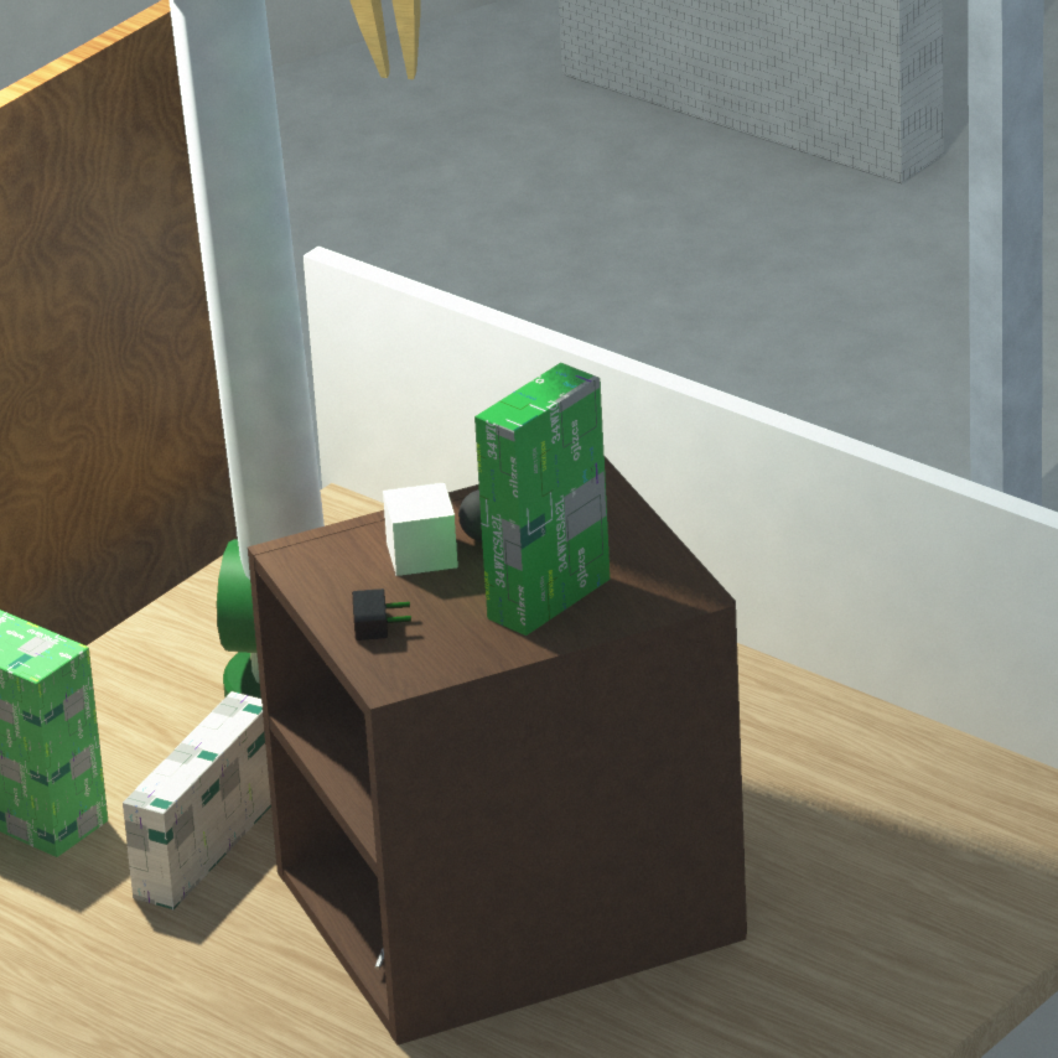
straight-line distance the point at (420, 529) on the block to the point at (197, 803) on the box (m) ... 0.33
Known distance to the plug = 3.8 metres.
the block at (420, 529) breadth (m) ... 0.05
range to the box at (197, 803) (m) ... 4.06
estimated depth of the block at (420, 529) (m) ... 3.86
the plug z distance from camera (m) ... 3.8
